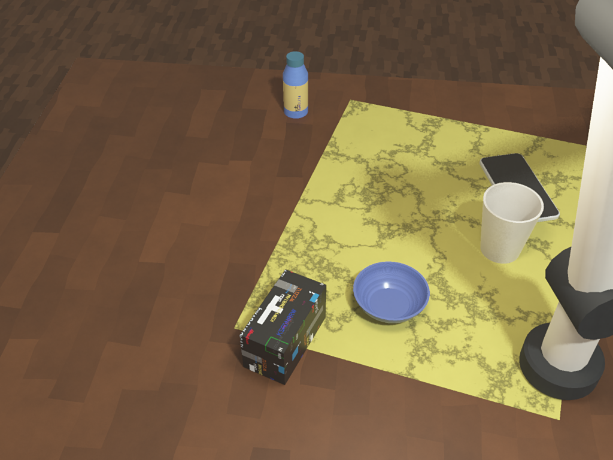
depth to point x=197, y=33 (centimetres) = 277.2
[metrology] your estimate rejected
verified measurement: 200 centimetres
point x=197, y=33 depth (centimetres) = 200
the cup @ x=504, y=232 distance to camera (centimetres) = 70.1
